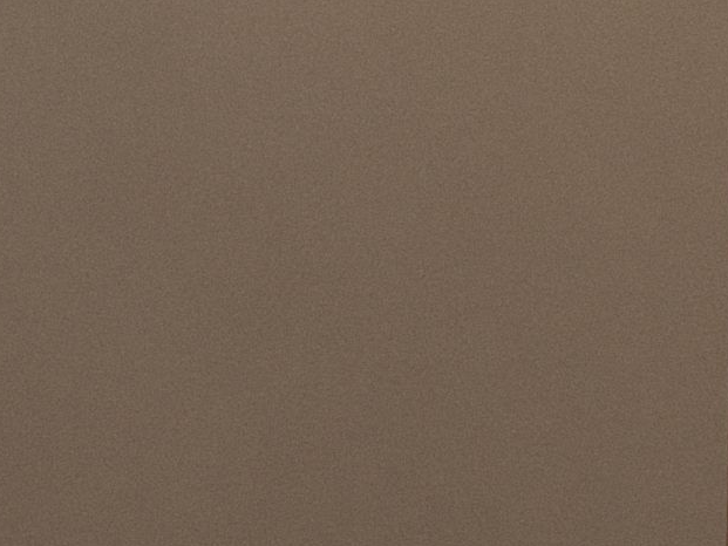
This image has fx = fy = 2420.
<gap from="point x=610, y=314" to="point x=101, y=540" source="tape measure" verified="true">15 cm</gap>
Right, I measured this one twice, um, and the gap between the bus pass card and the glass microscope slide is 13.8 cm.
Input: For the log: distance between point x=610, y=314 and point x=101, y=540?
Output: 15 cm
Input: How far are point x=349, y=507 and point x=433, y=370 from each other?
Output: 4.4 cm
